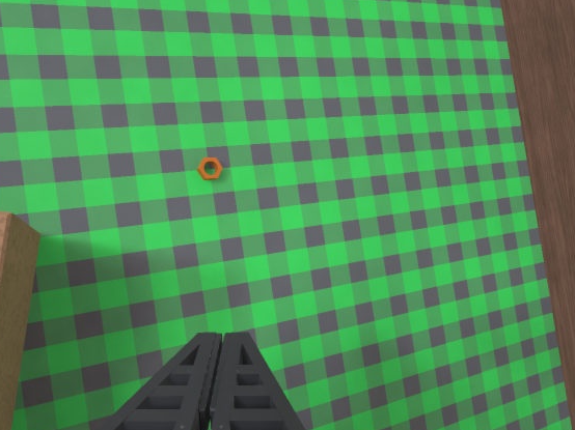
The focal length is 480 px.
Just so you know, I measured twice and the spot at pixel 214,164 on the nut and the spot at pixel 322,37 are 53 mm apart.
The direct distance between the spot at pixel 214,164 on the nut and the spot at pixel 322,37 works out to 53 mm.
